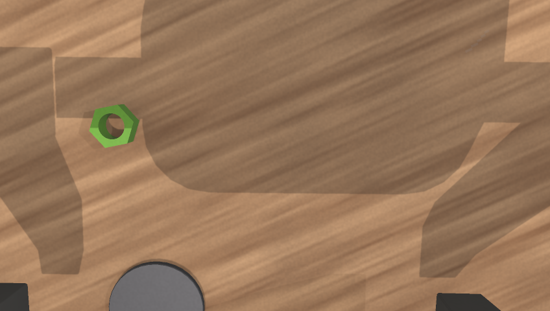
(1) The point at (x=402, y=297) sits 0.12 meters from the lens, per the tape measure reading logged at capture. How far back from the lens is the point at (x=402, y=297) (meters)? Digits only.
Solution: 0.12
